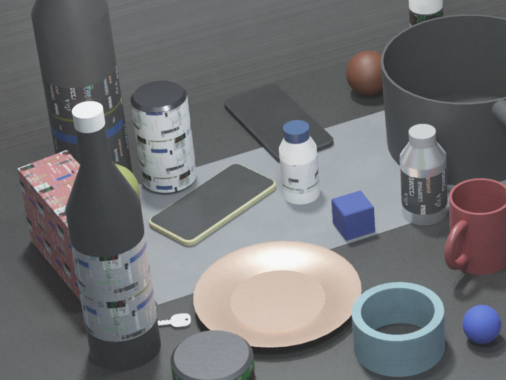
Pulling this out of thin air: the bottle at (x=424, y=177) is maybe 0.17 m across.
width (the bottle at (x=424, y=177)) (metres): 0.05
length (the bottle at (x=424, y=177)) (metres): 0.12
